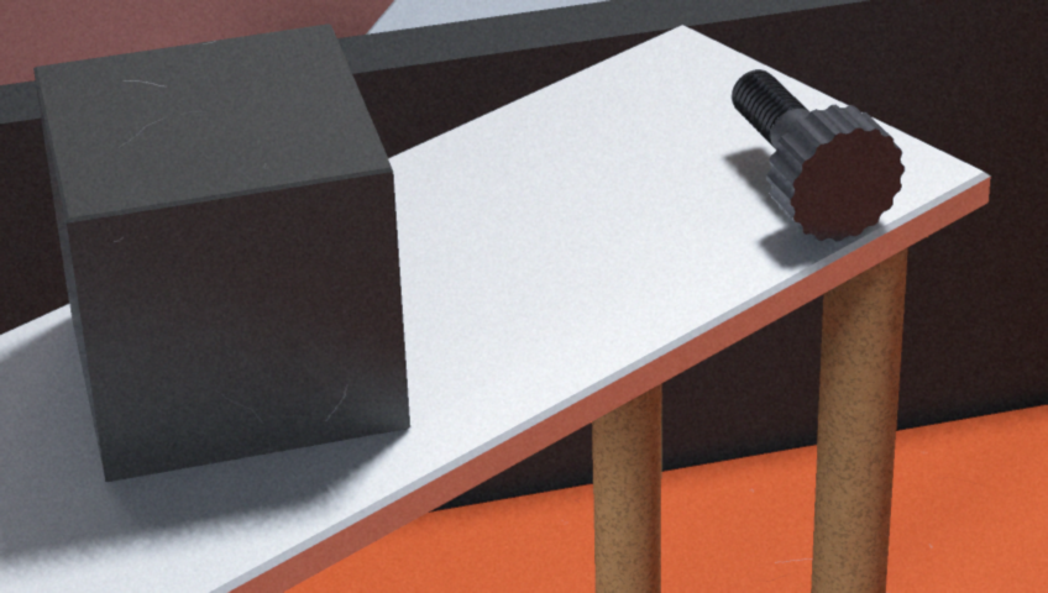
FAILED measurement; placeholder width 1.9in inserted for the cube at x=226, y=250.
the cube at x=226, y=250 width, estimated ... 2.1in
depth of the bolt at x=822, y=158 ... 18.6in
